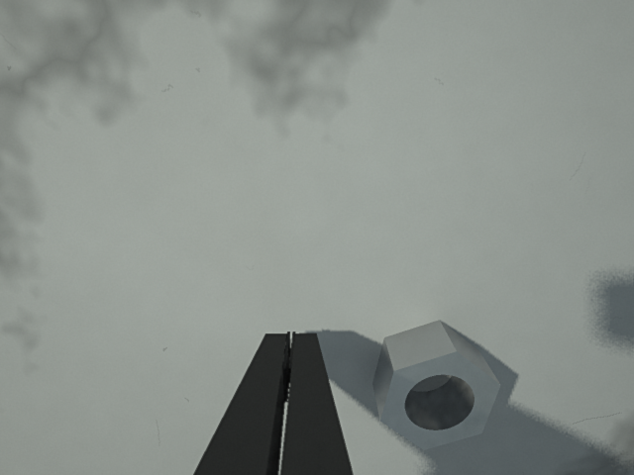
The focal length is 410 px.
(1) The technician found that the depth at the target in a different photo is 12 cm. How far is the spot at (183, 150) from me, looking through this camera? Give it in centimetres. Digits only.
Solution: 13.5
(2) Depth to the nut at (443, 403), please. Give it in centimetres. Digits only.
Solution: 16.1
